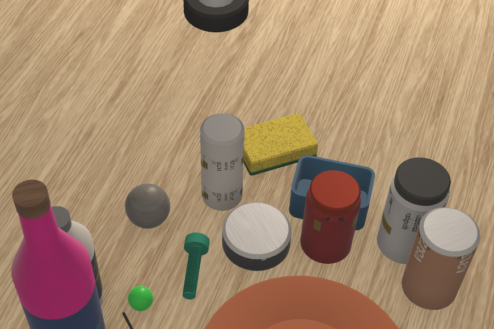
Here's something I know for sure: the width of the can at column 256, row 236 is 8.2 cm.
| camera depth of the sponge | 110.6 cm |
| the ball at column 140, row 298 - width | 2.9 cm |
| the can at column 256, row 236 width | 8.2 cm |
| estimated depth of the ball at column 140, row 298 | 95.8 cm |
